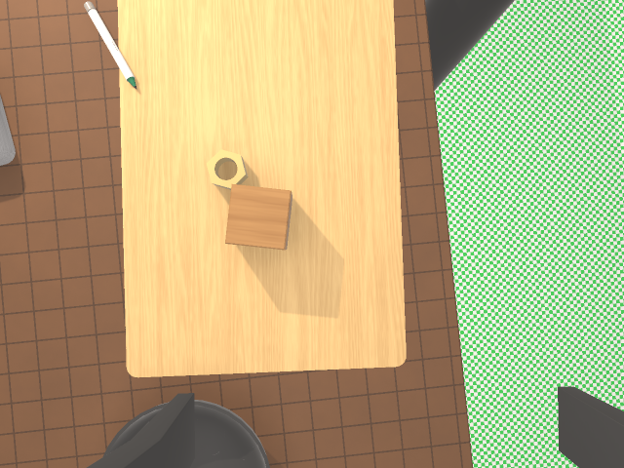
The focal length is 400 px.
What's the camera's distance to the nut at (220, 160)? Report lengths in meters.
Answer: 0.372 m.
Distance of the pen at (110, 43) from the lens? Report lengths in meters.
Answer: 0.375 m.
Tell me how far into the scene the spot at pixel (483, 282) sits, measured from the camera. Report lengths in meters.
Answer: 1.028 m.
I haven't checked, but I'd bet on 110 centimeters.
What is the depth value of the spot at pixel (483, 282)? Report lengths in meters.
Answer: 1.028 m.
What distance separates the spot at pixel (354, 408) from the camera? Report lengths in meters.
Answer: 0.384 m.
